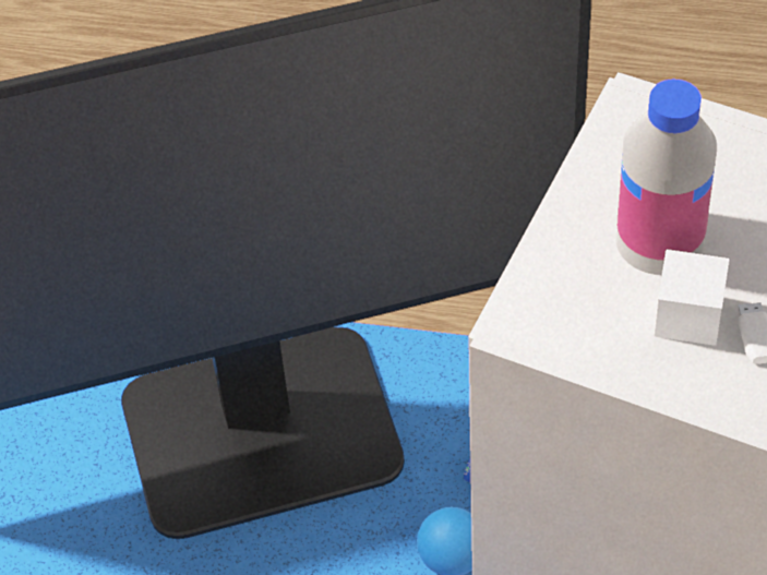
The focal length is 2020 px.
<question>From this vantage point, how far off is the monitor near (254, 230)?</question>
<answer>59.9 in.</answer>
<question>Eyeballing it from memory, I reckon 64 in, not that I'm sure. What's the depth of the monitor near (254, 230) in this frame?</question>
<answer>59.9 in.</answer>
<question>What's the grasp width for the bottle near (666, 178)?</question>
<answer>2.1 in.</answer>
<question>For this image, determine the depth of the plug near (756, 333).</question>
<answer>47.3 in.</answer>
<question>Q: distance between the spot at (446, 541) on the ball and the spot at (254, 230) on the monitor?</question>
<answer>11.7 in.</answer>
